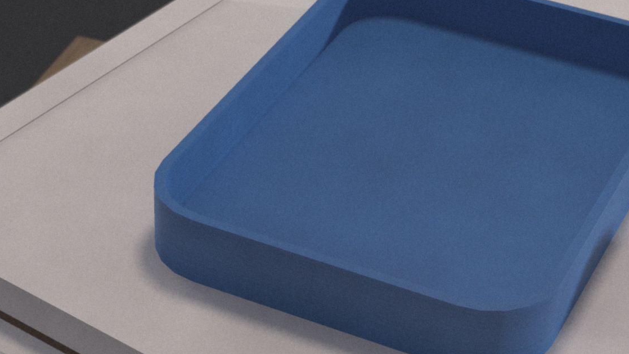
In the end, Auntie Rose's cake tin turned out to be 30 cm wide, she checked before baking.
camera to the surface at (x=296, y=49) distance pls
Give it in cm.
~57.4 centimeters.
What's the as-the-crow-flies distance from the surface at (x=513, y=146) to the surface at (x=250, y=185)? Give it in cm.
~8.4 centimeters.
